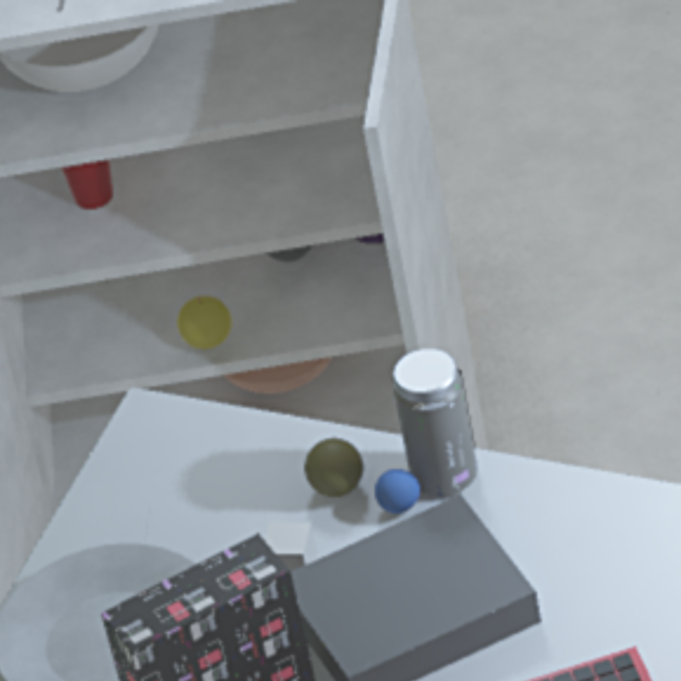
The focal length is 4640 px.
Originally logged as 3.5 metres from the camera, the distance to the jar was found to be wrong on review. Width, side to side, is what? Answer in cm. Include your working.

Depth ≈ 432.6 cm
Endpoints: (400, 429), (467, 416)
Size in the image = √((467 − 400)² + (429 − 416)²) = 68 px
Physical size = depth × size in the image / focal length = 432.6 × 68 / 4640 = 6.3 cm
